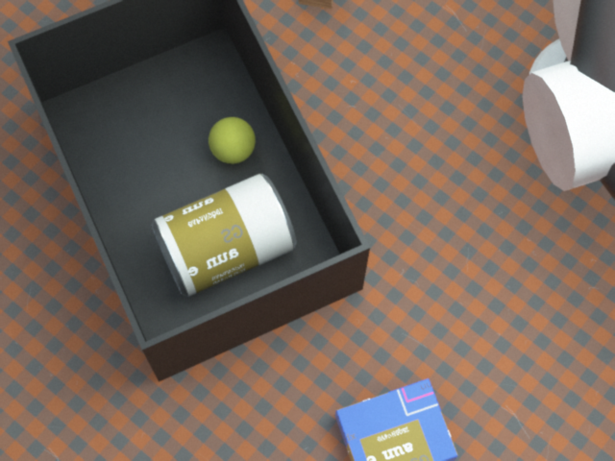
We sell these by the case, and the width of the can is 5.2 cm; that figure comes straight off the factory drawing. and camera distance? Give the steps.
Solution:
Real size ≈ 5.2 cm, as given
Opposite edges: (208, 196), (242, 271)
Size in pixels = sqrt((242 - 208)^2 + (271 - 196)^2) = 82 px
Focal length ≈ 1210 px
Depth = focal length * real size / size in pixels = 1210 * 5.2 / 82 = 76.7 cm
